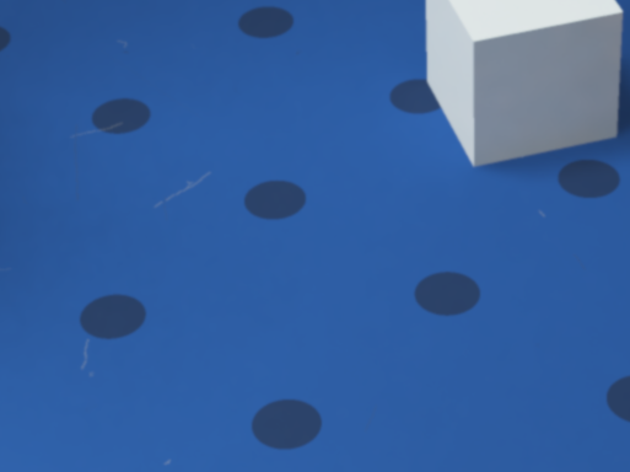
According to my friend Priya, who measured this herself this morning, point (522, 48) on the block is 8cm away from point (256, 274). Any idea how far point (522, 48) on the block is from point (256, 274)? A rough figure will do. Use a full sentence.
In the real scene, point (522, 48) on the block and point (256, 274) are separated by 8cm, point to point.
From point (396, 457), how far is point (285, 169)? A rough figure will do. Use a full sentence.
Taking depth into account, point (396, 457) and point (285, 169) are 10cm apart.
